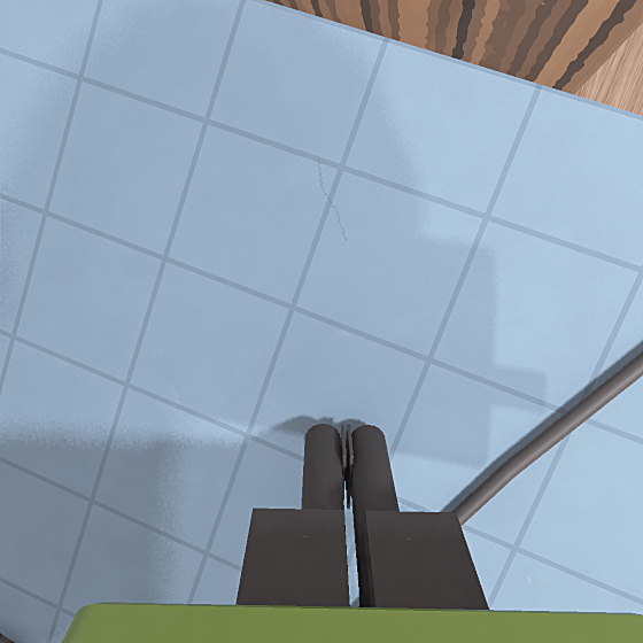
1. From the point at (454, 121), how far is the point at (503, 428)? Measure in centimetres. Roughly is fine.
10 cm
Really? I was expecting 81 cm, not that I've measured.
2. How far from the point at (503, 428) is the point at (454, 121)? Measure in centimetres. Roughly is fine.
10 cm
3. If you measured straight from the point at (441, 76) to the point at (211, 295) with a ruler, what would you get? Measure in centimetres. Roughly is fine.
10 cm
